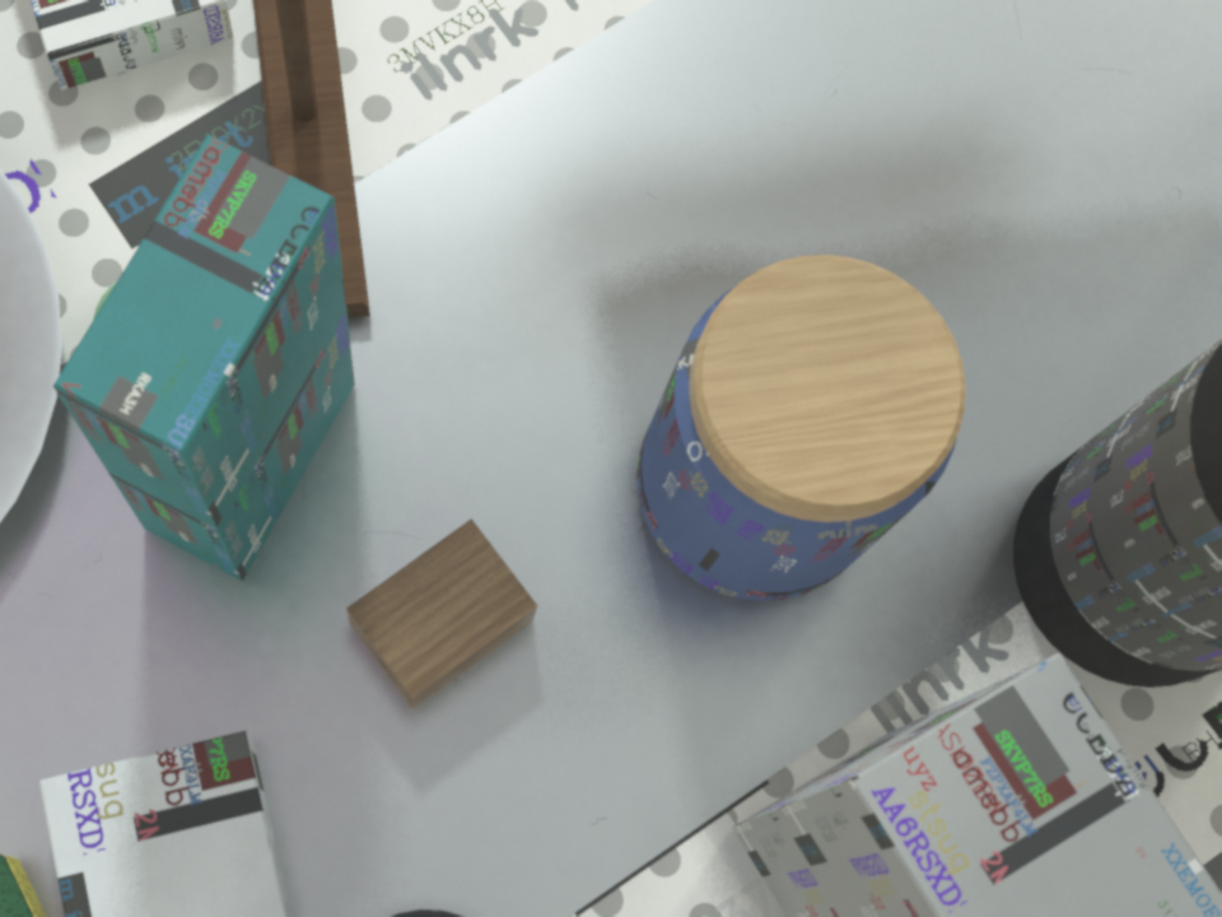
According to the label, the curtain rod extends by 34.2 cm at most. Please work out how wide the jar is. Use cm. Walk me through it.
Distance ≈ 54.6 cm
Endpoints: (697, 321), (891, 527)
Size in pixels = √((891 - 697)² + (527 - 321)²) = 283 px
Focal length ≈ 1840 px
True size = distance × size in pixels / focal length = 54.6 × 283 / 1840 = 8.4 cm
